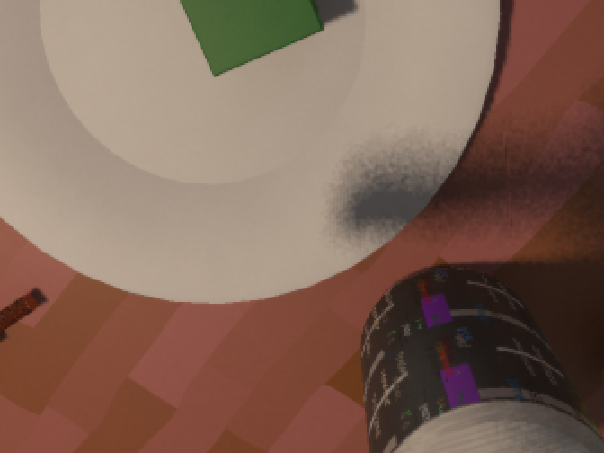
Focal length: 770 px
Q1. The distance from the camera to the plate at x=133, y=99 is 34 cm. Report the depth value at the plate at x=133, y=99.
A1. 34 cm

